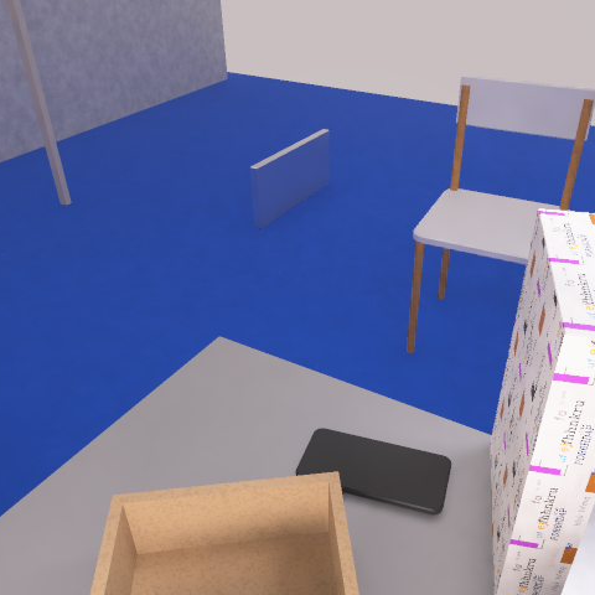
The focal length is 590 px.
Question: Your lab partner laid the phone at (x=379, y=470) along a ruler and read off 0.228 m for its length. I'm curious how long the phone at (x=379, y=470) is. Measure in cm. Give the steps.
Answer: Actual size = 22.8 cm (from the question)
Answer: 22.8 cm
